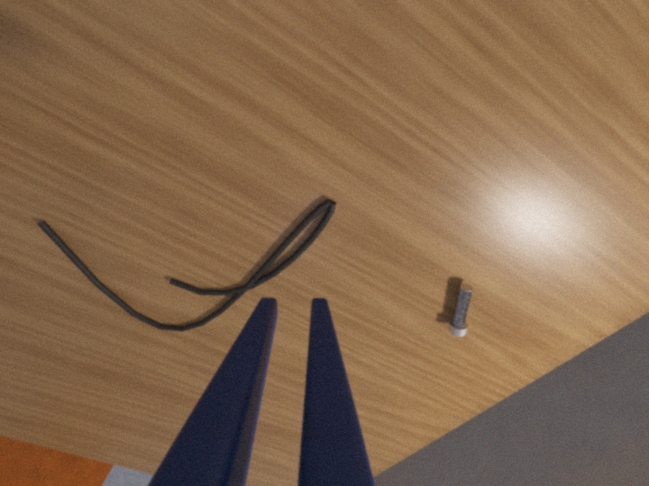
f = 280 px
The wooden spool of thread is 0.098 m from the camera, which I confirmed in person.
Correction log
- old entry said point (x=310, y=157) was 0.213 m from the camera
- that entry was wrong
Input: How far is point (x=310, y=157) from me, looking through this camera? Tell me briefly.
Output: Estimated at 0.187 m.
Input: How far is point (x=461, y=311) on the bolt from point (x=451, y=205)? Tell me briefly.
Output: Approximately 0.095 m.
